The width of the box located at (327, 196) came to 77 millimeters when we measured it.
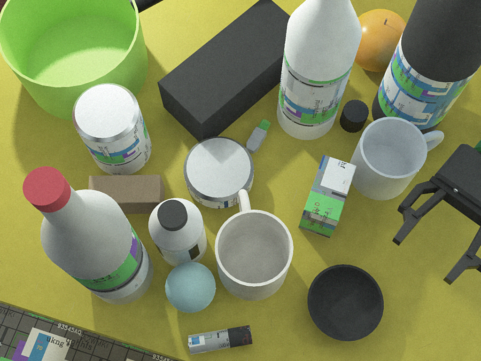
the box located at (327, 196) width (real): 77 millimeters.
